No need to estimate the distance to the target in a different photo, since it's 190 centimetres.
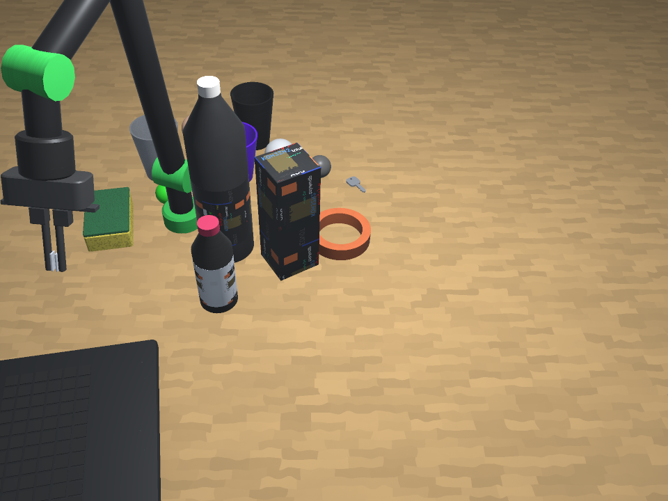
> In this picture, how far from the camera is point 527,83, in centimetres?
148.2
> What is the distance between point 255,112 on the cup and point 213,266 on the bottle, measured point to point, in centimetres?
40.3
